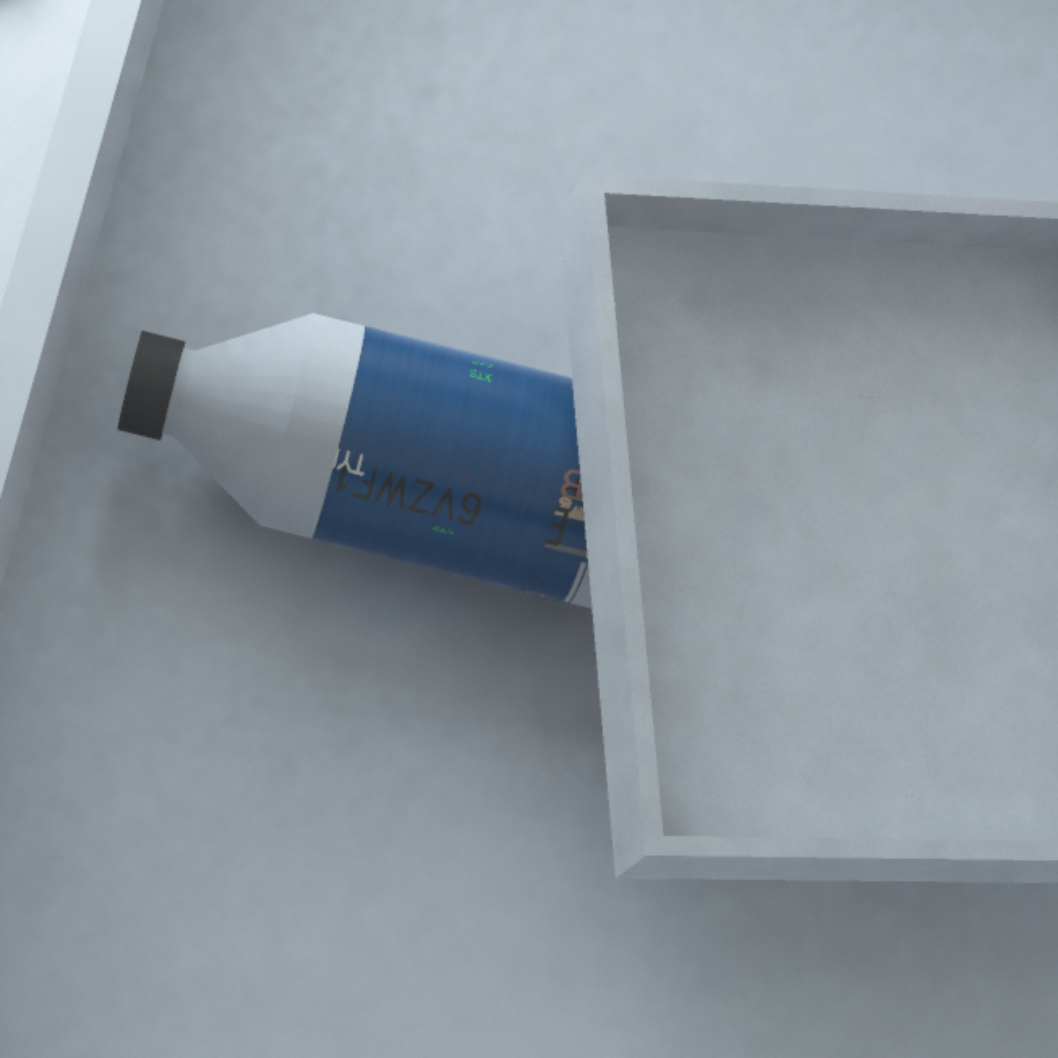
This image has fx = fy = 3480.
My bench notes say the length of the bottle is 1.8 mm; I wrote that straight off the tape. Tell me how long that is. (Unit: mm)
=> I think there's been a mix-up: it looks like 134 mm, not 1.8 mm.
